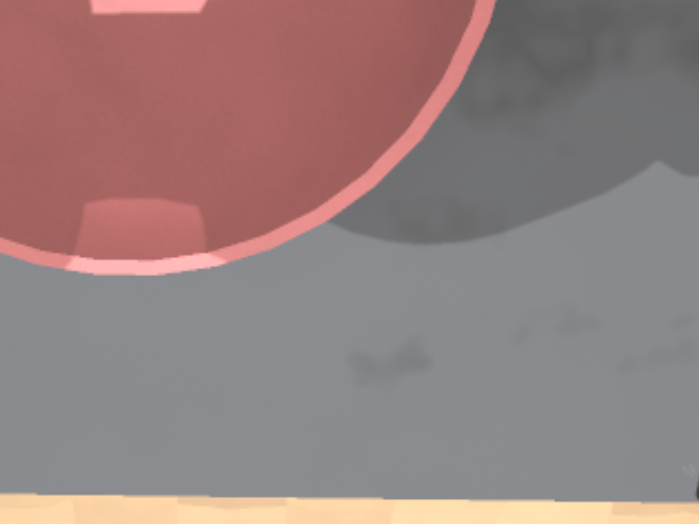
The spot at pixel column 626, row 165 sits 23.7 centimetres from the camera.
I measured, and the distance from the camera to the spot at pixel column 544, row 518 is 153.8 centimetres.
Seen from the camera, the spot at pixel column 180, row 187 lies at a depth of 21.2 centimetres.
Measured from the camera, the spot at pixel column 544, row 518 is 153.8 centimetres away.
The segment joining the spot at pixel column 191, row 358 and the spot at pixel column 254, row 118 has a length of 7.1 centimetres.
